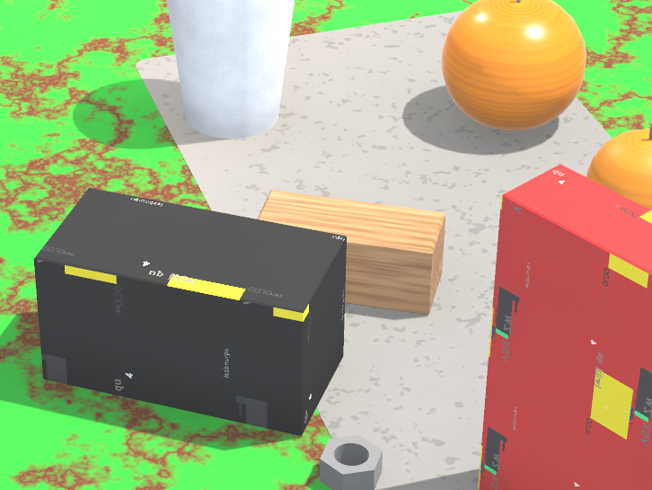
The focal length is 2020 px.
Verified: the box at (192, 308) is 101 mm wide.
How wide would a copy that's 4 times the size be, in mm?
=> 404 mm
